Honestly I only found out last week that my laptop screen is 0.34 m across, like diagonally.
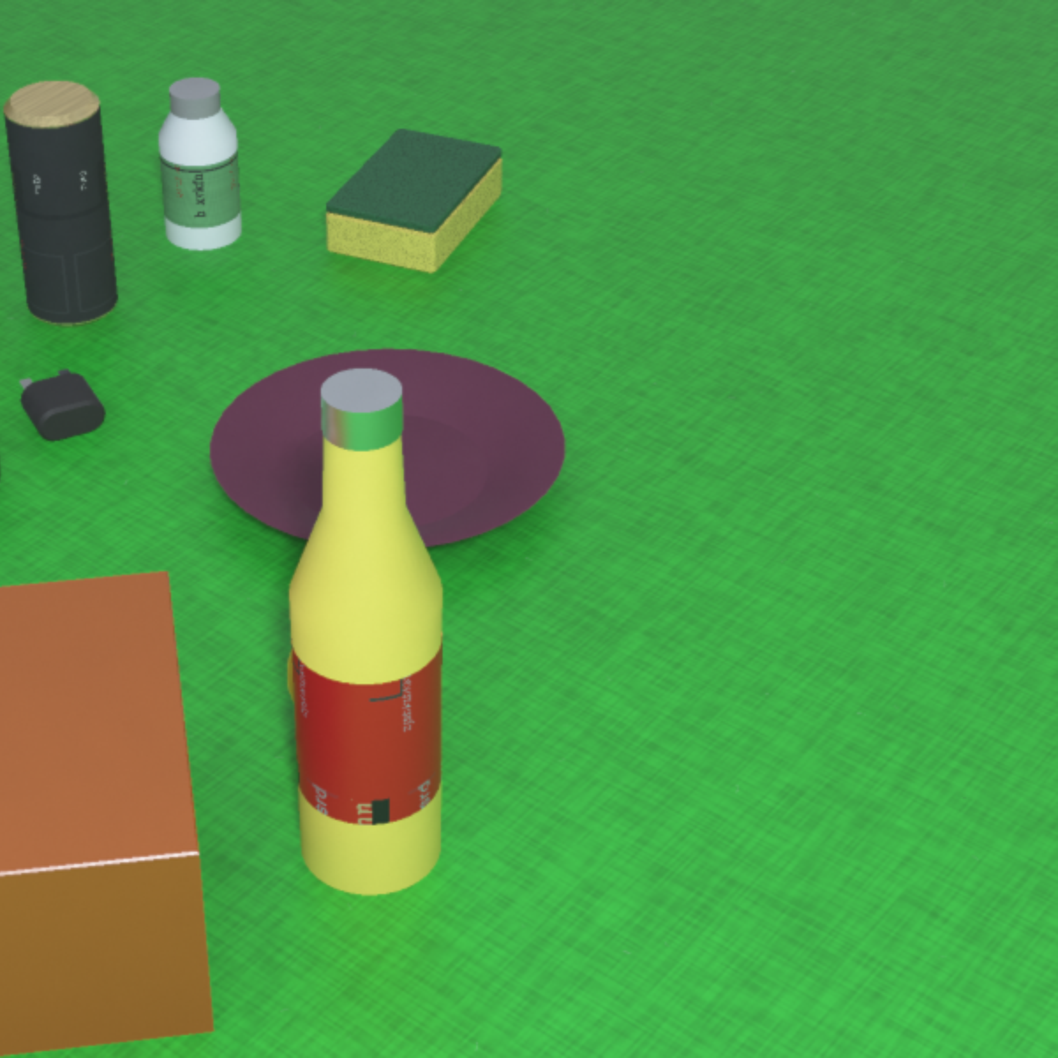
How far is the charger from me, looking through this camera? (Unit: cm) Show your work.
Physical size ≈ 3.8 cm
Endpoints: (27, 413), (96, 396)
Size in pixels = √((96 − 27)² + (413 − 396)²) = 71 px
Focal length ≈ 2280 px
Distance from the camera = focal length × physical size / size in pixels = 2280 × 3.8 / 71 = 122.0 cm
